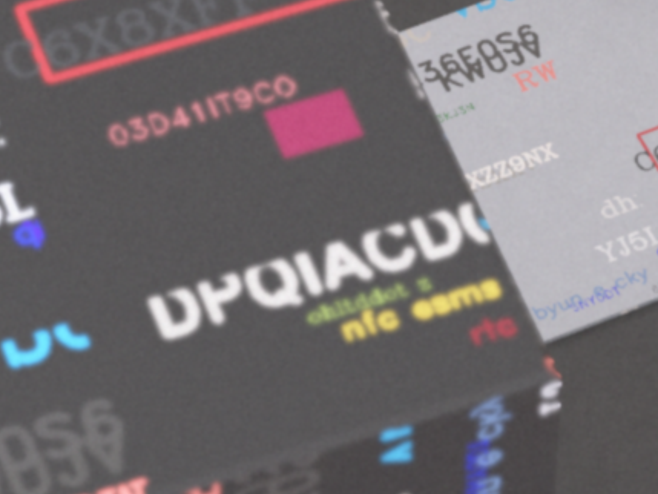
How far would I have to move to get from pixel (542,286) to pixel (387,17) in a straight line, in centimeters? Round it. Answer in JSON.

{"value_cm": 24}

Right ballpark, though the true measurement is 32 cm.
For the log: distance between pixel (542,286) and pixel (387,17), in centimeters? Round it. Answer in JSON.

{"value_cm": 32}

